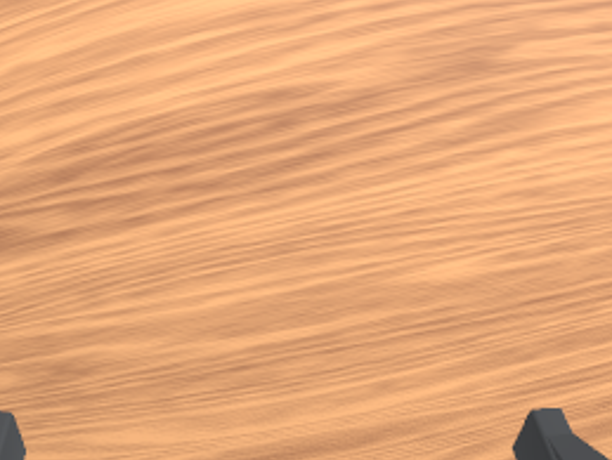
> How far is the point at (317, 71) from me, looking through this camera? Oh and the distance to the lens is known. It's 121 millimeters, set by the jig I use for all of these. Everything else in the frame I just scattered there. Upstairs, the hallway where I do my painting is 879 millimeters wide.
According to the information above, 121 millimeters.
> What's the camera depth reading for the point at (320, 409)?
The camera is 168 millimeters from the point at (320, 409).
